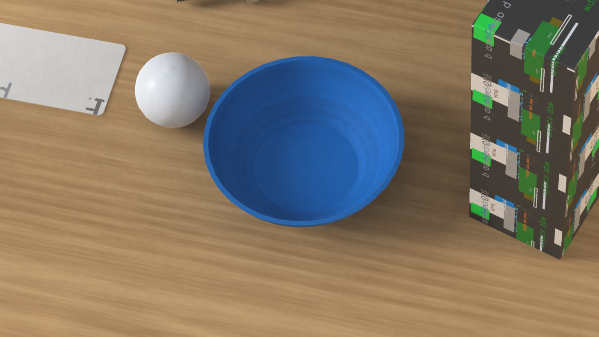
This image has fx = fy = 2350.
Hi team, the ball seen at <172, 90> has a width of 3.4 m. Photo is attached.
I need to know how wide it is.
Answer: Roughly 0.05 m. The 3.4 m figure must have the wrong number or unit.
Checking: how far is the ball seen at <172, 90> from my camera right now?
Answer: 1.4 m.
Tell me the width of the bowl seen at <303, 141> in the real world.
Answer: 0.12 m.
